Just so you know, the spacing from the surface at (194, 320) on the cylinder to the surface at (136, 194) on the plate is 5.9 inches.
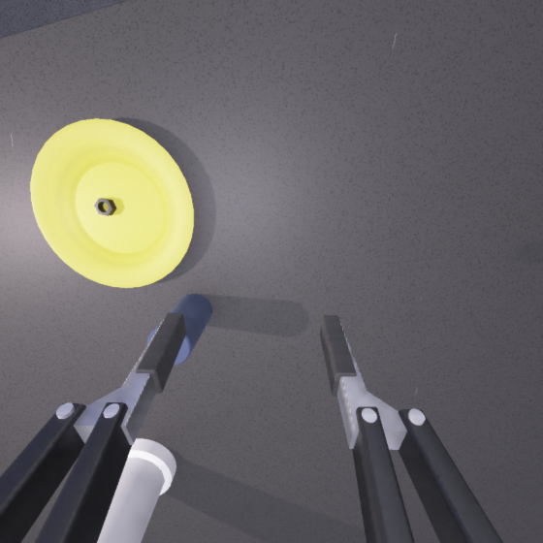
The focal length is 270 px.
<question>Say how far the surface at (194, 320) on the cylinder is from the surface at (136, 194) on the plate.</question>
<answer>It comes to 5.9 inches.</answer>
